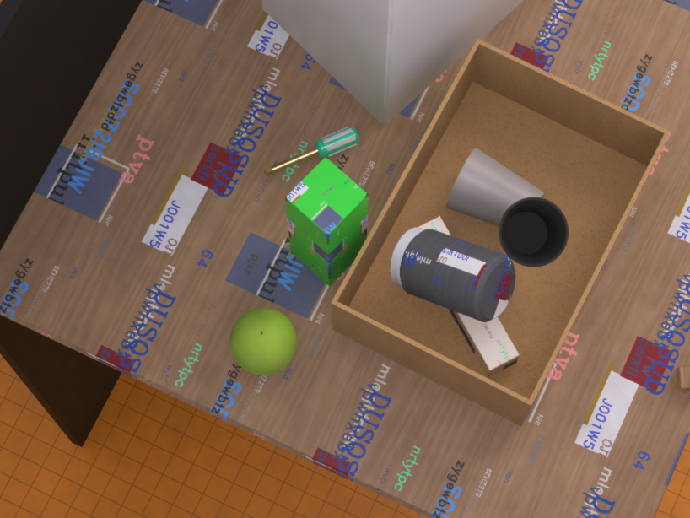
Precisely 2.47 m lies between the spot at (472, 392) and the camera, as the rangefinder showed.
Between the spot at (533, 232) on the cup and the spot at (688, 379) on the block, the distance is 0.31 m.
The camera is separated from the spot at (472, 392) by 2.47 m.
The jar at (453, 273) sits 2.39 m from the camera.
